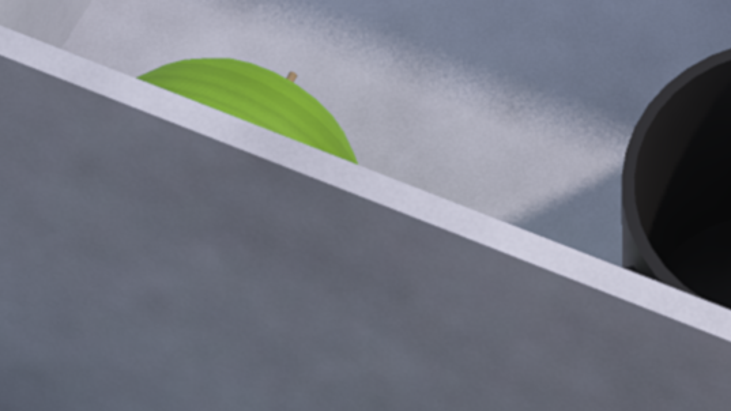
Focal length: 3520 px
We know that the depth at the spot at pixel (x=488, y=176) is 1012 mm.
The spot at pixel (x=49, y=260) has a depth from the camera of 839 mm.
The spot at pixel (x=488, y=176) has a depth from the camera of 1012 mm.
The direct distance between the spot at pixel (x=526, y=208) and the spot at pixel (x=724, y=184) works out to 118 mm.
